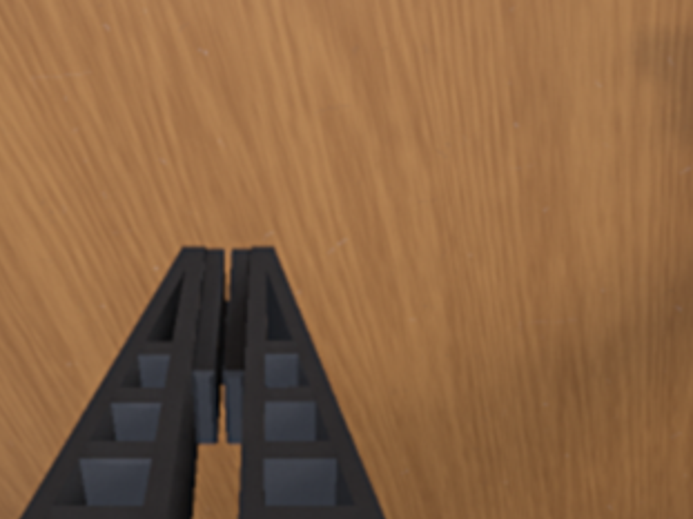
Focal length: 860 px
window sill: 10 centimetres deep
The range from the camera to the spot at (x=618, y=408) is 46.2 centimetres.
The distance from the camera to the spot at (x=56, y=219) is 37.3 centimetres.
